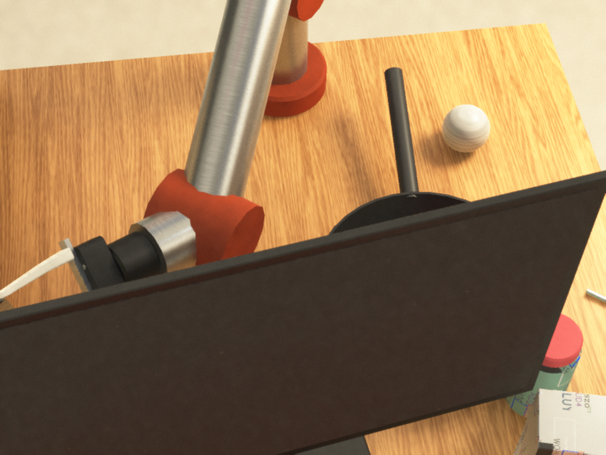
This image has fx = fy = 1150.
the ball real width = 0.06 m.
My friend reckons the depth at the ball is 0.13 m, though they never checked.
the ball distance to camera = 1.33 m.
